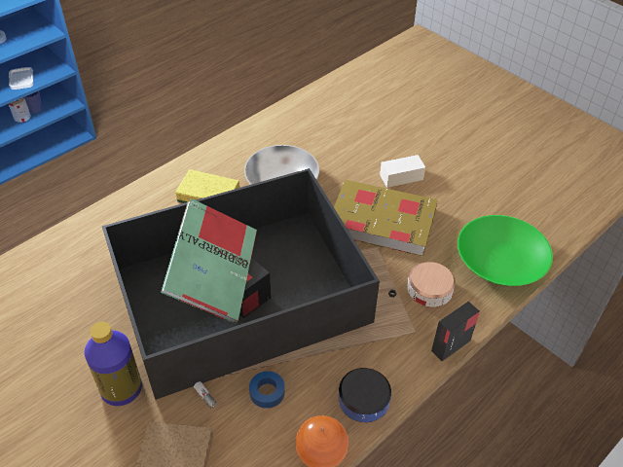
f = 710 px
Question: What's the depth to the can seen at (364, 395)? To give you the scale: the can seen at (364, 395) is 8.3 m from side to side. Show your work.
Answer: 8.3 m can't be right, so I'll go by the picture.
Actual span ≈ 8.3 cm
Edge pixels: (339, 395), (390, 395)
Span in the image = 390 − 339 = 51 px
Depth = focal length × actual span / span in the image = 710 × 8.3 / 51 = 115.5 cm
